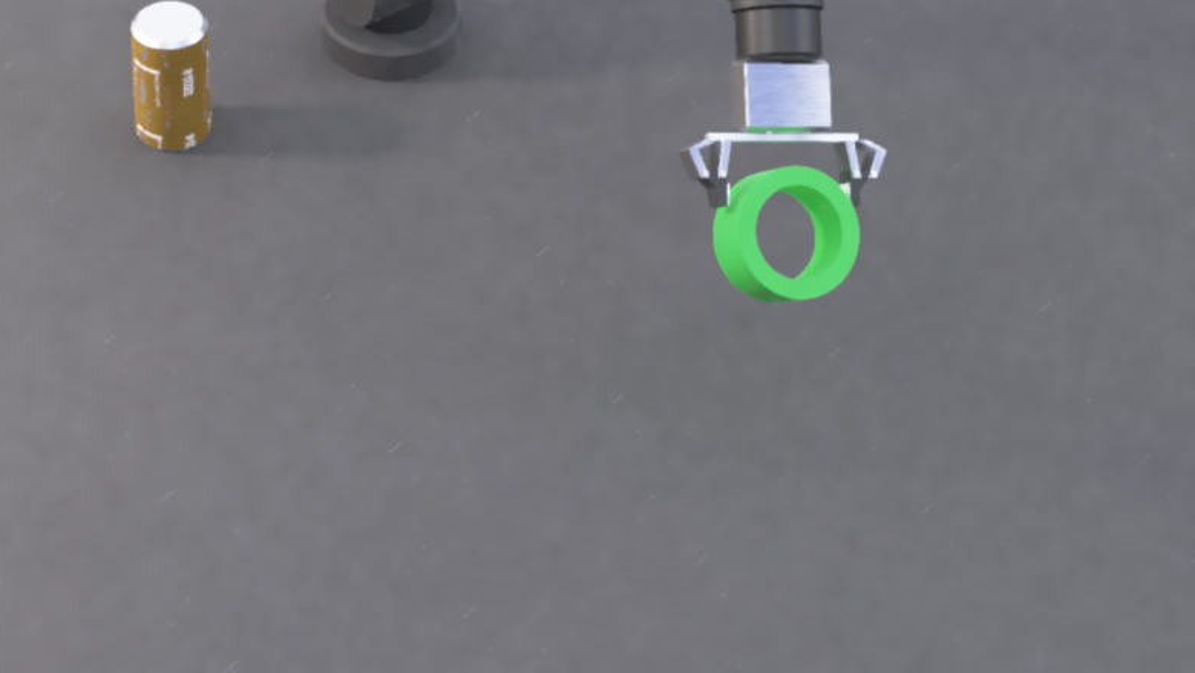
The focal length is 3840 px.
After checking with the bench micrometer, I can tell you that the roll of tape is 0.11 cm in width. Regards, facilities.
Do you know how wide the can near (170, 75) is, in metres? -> 0.07 metres
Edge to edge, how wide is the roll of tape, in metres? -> 0.11 cm can't be right. It looks like about 0.11 metres.
